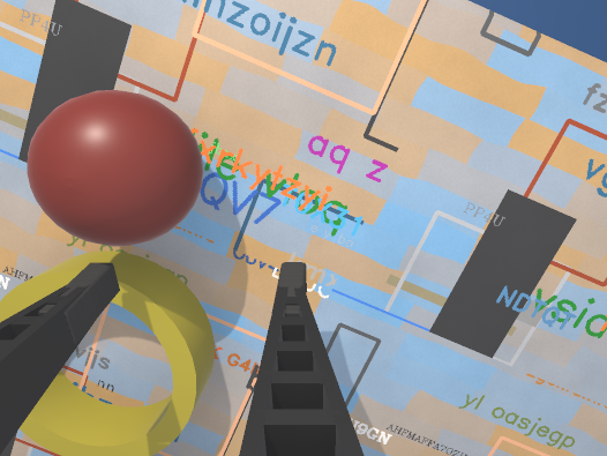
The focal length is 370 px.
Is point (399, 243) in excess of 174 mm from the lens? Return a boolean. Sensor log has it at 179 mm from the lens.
true

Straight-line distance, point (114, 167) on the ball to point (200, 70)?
68 mm

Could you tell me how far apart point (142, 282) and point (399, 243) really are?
121 mm

